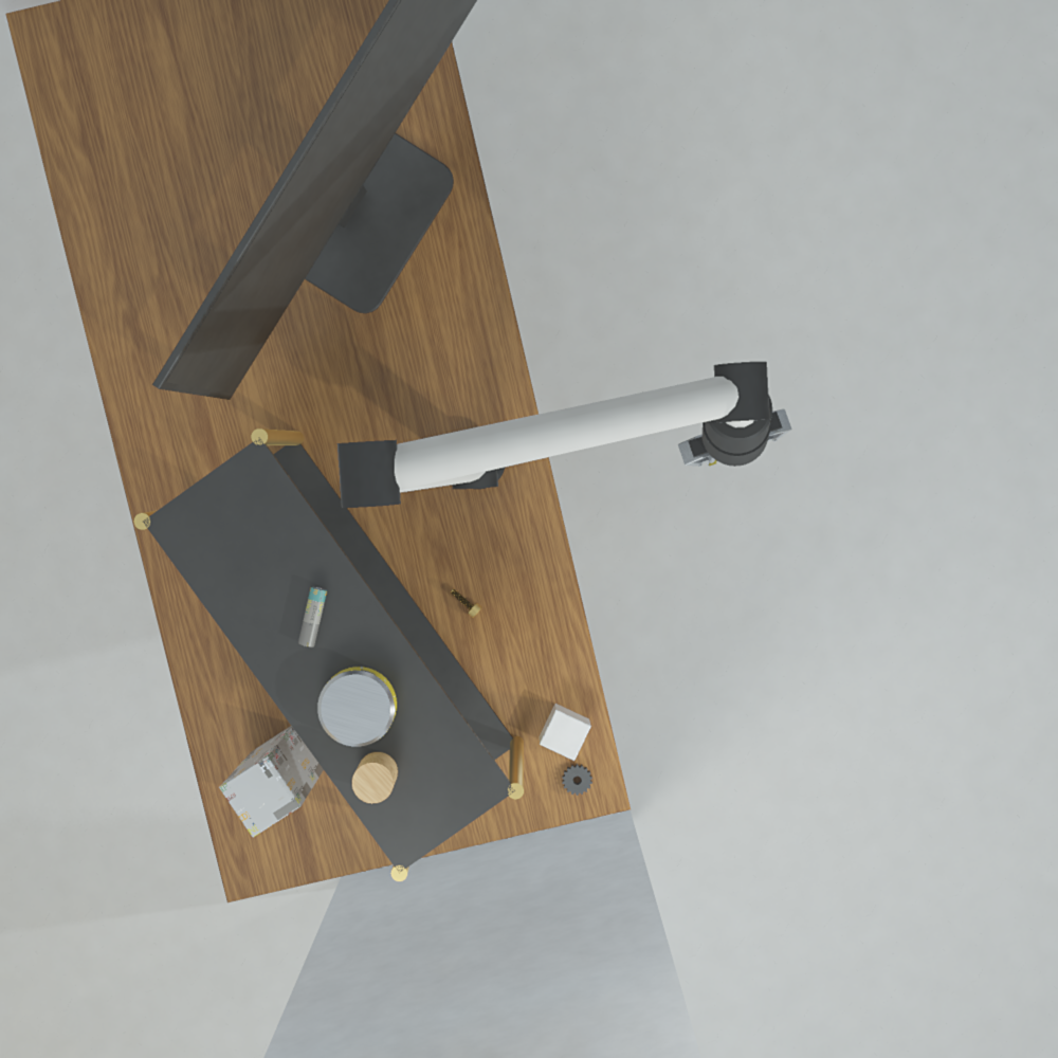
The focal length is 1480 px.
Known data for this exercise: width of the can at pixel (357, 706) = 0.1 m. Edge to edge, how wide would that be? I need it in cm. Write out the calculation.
Actual size ≈ 10.0 cm (as stated)
Answer: 10.0 cm
